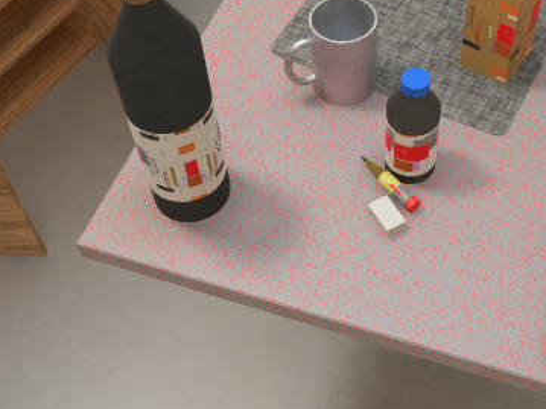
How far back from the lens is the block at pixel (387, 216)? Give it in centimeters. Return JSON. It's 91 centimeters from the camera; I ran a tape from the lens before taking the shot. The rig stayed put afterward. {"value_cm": 91}
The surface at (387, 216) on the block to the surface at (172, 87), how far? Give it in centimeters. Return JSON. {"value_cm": 27.4}
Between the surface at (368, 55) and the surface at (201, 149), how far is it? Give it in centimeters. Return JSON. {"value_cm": 23.4}
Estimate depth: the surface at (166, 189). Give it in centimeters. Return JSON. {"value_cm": 89.8}
